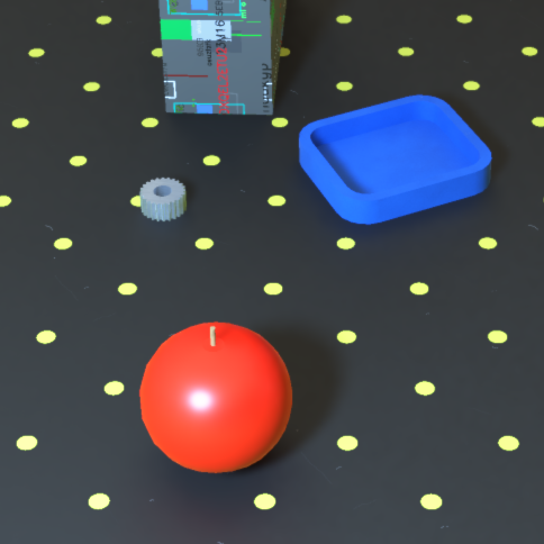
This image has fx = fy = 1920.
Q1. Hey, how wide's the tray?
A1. 10 cm

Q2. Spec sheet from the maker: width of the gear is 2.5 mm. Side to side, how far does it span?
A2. That 2.5 mm doesn't fit this picture. I'd estimate 2.5 cm.

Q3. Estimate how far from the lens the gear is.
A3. 108.2 cm

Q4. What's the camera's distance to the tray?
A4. 112.6 cm

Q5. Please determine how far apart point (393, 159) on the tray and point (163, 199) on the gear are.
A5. 14.1 cm

